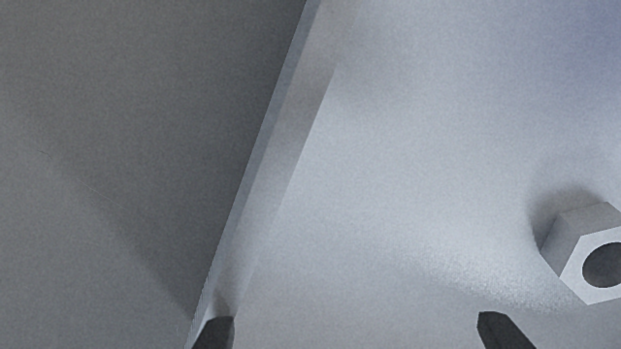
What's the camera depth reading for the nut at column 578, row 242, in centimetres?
Approx. 17.5 centimetres.

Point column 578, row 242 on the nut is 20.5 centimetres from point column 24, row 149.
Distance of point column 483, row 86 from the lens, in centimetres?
Approx. 16.9 centimetres.

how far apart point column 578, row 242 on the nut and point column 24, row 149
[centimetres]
20.5 centimetres.

